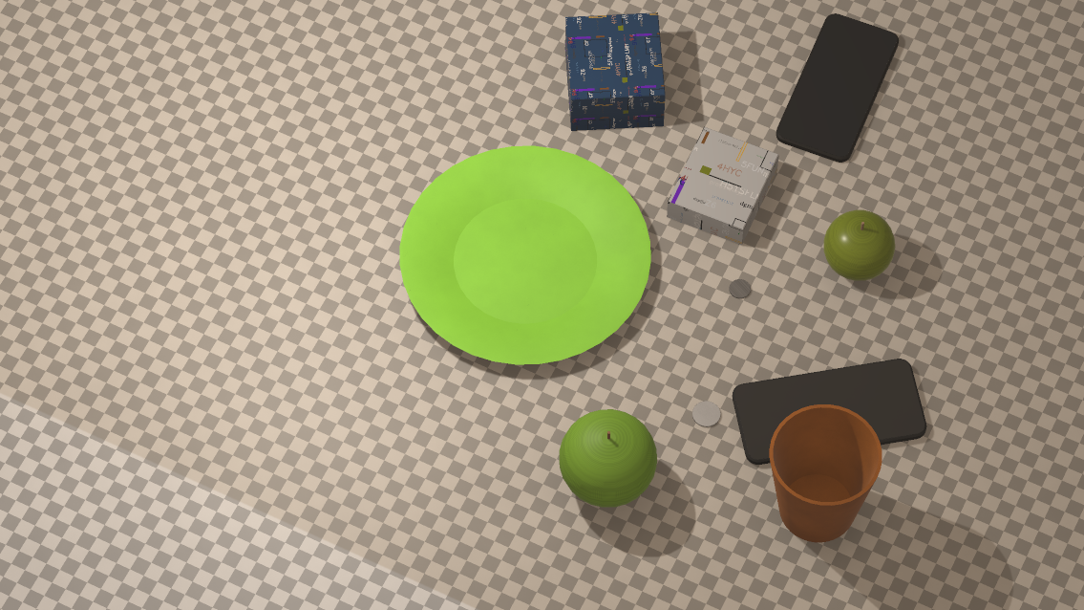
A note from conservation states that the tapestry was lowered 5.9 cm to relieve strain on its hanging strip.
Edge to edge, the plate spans 22 cm.
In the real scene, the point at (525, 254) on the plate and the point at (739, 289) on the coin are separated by 19 cm, point to point.
